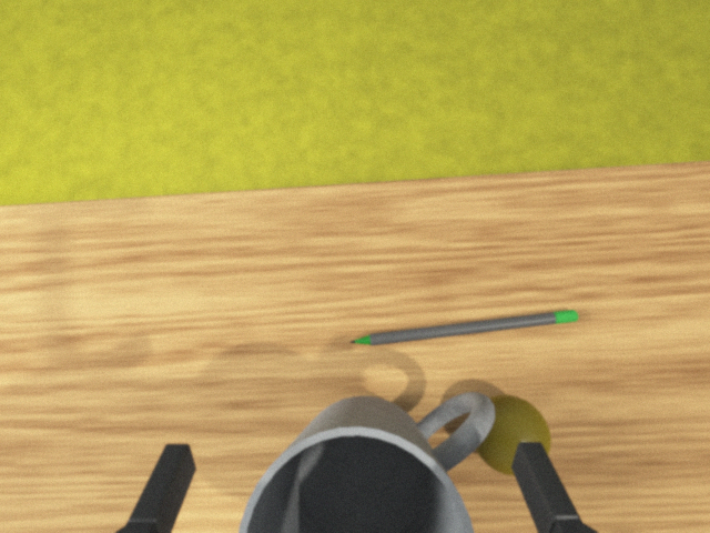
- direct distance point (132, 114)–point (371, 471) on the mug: 1564 mm
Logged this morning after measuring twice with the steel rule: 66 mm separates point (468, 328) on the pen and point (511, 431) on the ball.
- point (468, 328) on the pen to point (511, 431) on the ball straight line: 66 mm
